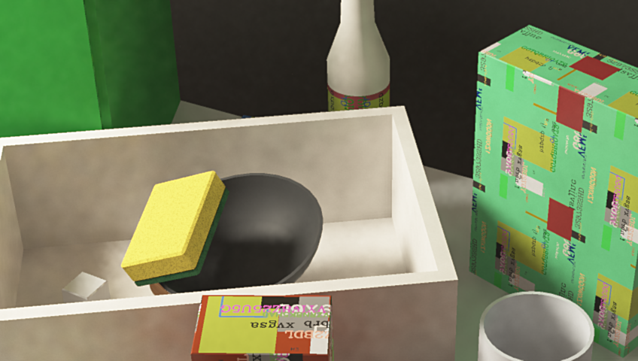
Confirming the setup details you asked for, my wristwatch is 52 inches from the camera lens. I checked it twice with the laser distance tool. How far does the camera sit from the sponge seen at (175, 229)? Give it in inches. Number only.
41.7

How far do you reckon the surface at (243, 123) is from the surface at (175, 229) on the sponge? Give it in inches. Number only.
6.3

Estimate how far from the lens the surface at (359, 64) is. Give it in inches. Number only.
47.7

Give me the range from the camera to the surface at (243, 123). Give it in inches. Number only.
46.5

